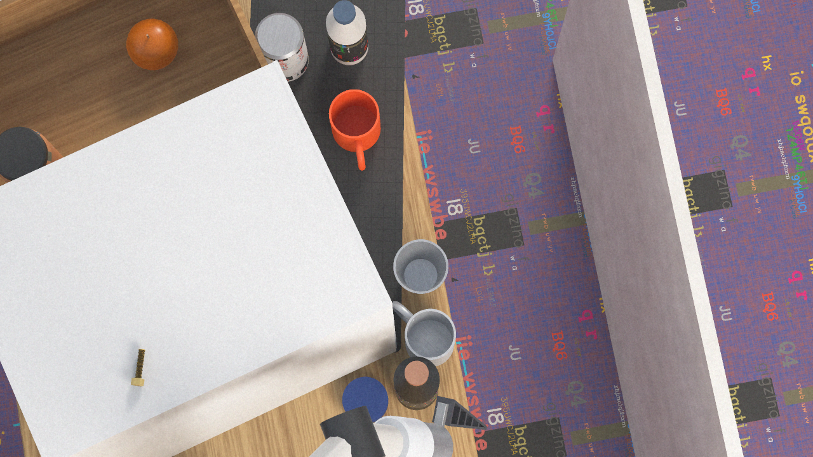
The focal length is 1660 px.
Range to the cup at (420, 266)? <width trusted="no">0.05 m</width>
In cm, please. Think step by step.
Real span ≈ 7.4 cm
Opposite edges: (393, 266), (448, 266)
Span in the image = 448 - 393 = 55 px
Depth = focal length × real span / span in the image = 1660 × 7.4 / 55 = 223.3 cm
